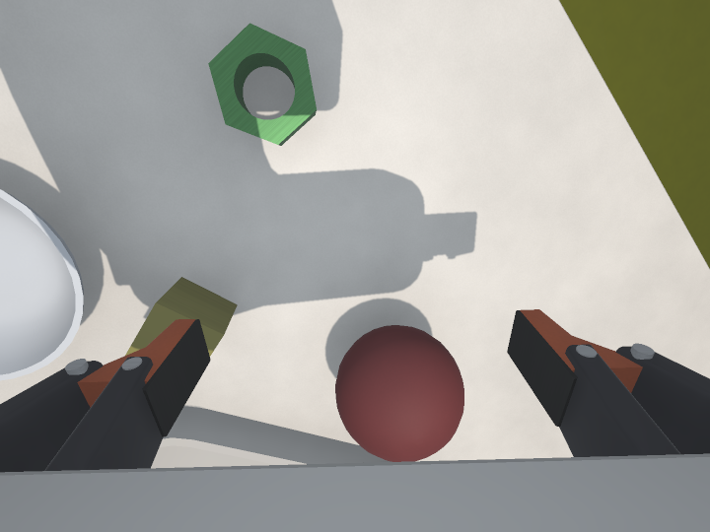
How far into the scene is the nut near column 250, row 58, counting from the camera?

About 13 centimeters.

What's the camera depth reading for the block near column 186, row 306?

About 15.2 centimeters.

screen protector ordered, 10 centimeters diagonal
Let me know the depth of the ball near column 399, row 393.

About 14.2 centimeters.

